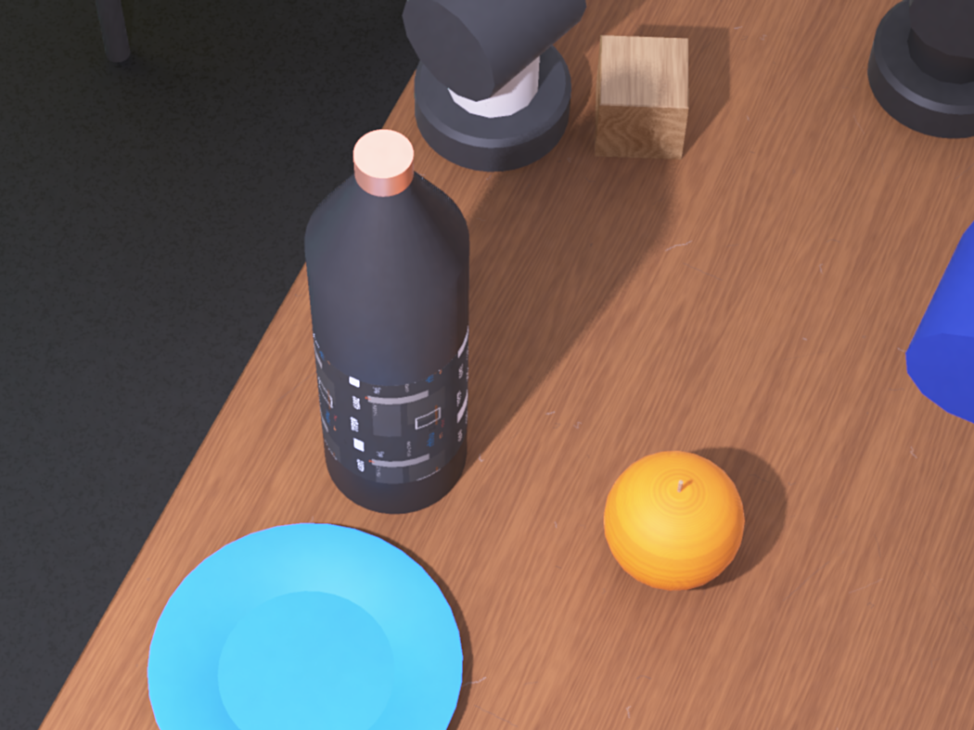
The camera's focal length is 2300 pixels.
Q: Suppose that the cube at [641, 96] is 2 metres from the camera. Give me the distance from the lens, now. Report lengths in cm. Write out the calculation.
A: Depth = 200.0 cm (from the question)
So the depth is 200.0 cm.
